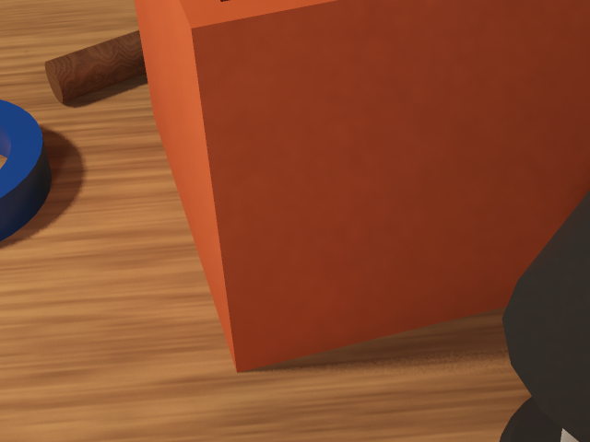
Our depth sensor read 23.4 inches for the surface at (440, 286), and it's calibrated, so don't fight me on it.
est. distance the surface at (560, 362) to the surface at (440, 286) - 7.9 inches.
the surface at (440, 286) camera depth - 23.4 inches.
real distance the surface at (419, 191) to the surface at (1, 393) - 9.4 inches.
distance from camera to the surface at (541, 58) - 20.4 inches.
